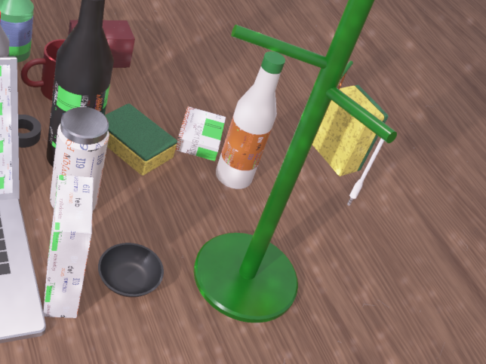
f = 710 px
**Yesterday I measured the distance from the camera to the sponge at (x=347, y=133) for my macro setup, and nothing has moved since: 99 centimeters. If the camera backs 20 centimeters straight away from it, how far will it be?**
119 centimeters

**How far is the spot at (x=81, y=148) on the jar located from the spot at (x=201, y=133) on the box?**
32 centimeters

